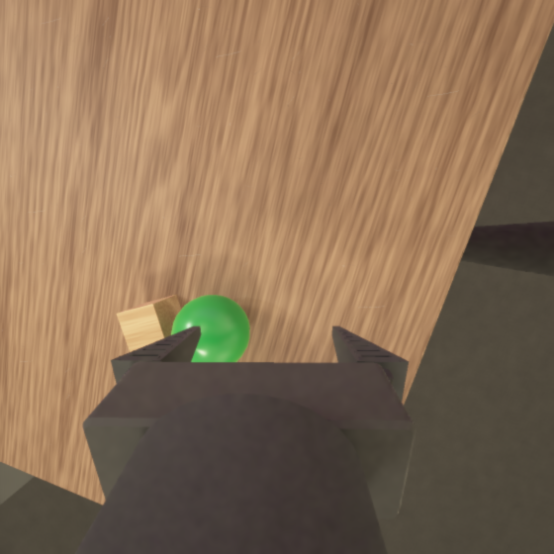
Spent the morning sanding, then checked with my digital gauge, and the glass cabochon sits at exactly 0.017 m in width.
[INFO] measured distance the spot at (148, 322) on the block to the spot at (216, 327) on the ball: 0.064 m.
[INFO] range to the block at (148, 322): 0.197 m.
